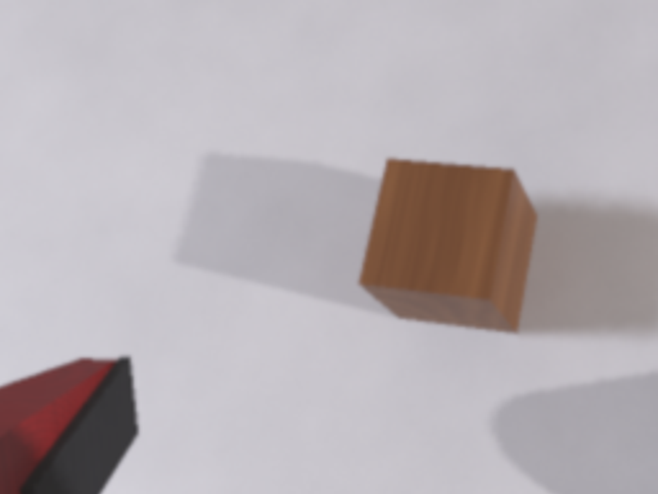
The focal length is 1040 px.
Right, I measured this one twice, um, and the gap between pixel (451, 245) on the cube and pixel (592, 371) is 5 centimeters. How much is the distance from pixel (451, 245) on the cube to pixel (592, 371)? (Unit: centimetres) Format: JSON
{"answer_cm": 5}
